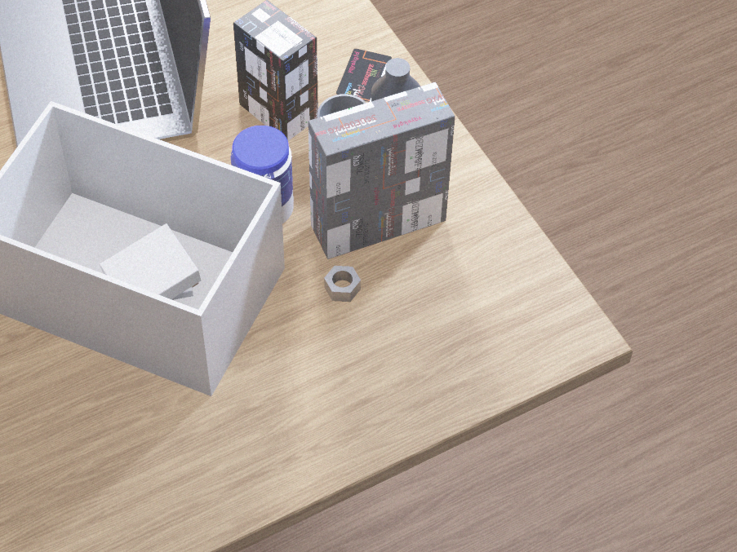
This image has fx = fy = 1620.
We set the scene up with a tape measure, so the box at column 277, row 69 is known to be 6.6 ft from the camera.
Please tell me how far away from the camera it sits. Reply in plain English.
You said it's 6.6 ft.
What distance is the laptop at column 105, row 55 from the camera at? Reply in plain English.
The camera is 7.2 ft from the laptop at column 105, row 55.
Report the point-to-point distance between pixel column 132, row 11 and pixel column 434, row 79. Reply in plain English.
4.2 ft
